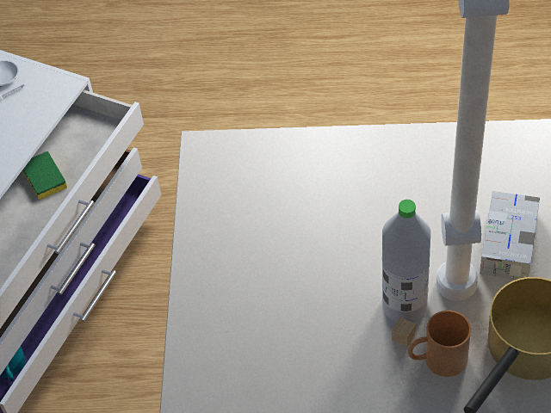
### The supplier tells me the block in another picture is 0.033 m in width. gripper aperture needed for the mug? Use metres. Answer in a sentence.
The span of the mug from edge to edge is 0.09 m.

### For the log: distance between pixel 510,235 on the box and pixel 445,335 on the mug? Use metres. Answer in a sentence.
In the real scene, pixel 510,235 on the box and pixel 445,335 on the mug are separated by 0.25 m, point to point.

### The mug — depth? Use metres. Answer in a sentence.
Measured from the camera, the mug is 2.36 m away.

